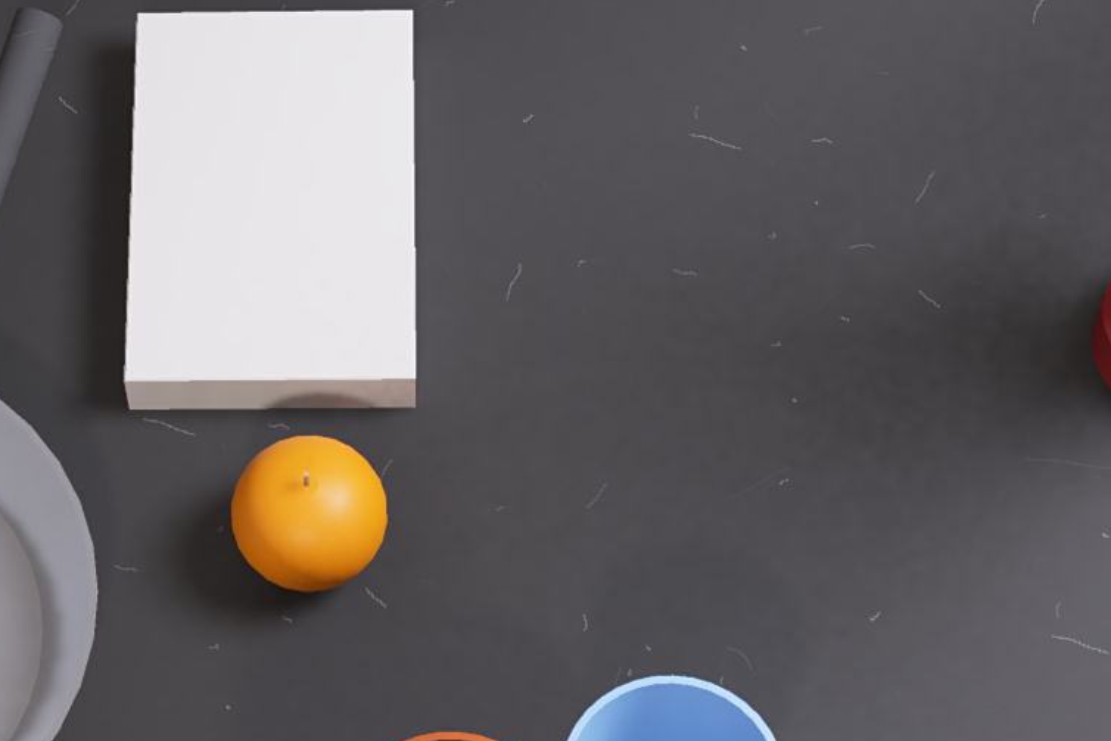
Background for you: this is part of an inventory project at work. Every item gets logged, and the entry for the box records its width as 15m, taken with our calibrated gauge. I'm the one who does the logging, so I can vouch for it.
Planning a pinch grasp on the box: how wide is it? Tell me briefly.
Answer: Roughly 0.13m. The 15m figure must have the wrong number or unit.
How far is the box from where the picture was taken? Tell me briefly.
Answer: Maybe 1.45m.
